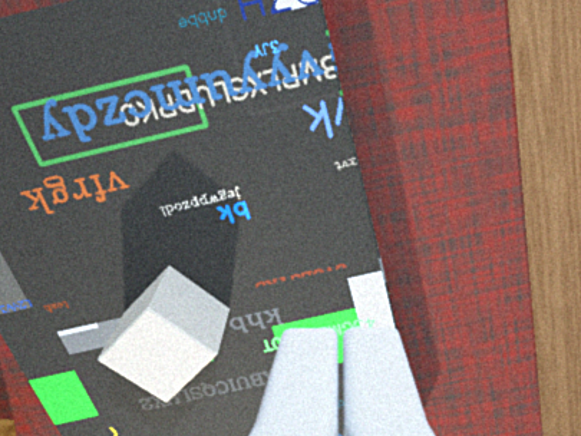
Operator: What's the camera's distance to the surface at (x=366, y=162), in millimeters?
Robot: Approximately 241 millimeters.
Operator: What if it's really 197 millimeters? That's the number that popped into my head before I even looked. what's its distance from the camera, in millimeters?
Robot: Approximately 241 millimeters.
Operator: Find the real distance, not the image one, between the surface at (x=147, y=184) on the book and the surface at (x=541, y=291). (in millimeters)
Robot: Approximately 959 millimeters.
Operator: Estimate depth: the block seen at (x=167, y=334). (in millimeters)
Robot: Approximately 212 millimeters.
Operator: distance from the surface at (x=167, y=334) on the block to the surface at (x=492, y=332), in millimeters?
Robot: Approximately 167 millimeters.
